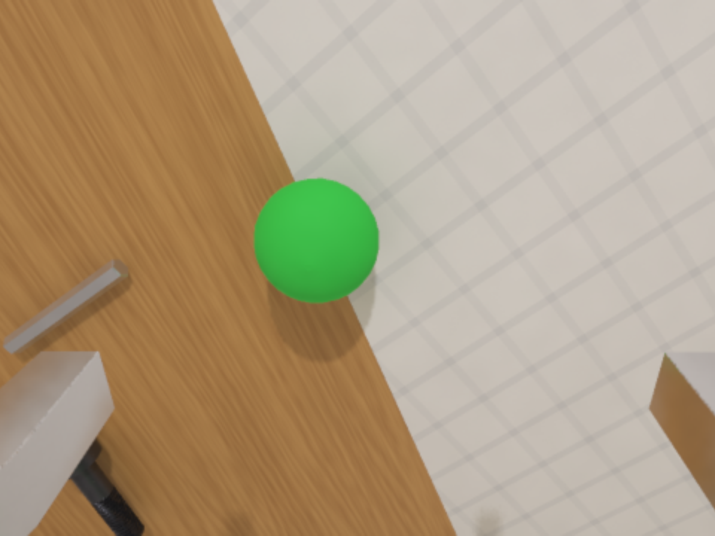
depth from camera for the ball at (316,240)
16.6 centimeters
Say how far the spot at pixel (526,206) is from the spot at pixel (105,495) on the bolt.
22.8 centimeters
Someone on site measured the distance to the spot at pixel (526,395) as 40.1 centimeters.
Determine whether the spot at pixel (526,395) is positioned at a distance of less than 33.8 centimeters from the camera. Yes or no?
no
